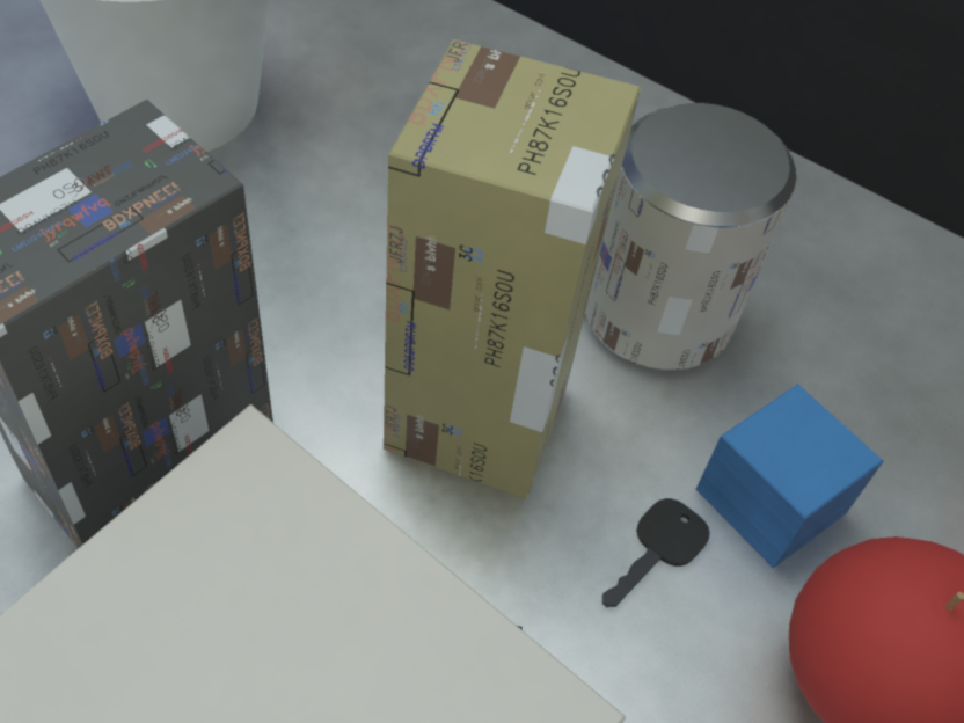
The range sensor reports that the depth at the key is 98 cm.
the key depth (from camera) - 98 cm.
